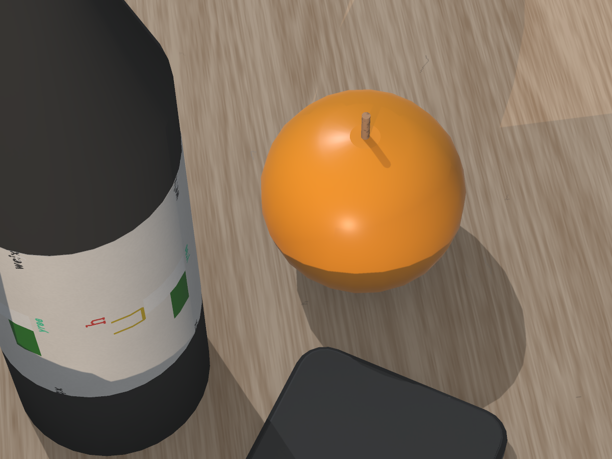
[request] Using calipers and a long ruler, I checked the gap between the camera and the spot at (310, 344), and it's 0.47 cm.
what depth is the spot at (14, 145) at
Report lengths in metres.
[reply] Approx. 0.329 metres.
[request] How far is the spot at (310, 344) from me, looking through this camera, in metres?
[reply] 0.47 cm can't be right. It looks like about 0.474 metres.
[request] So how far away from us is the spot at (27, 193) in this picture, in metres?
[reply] Approx. 0.337 metres.
